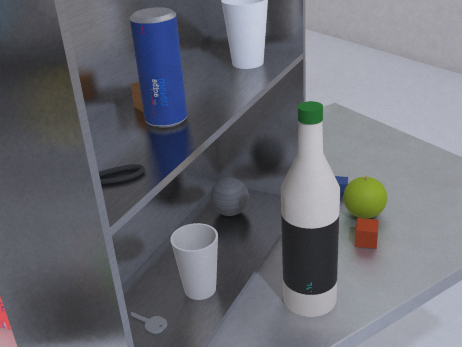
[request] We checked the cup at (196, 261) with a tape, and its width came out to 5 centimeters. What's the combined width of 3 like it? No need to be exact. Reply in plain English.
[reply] Going by the figure you gave, it's 15 centimeters.
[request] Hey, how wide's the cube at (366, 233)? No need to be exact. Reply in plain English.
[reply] The span of the cube at (366, 233) from edge to edge is 3 centimeters.
